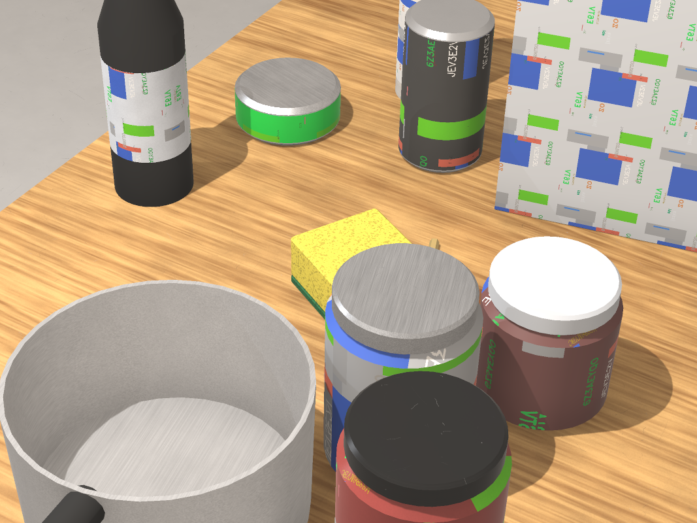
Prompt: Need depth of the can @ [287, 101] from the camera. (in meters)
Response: 1.058

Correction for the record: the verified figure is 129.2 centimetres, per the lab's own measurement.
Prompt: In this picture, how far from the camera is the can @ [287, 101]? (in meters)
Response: 1.292

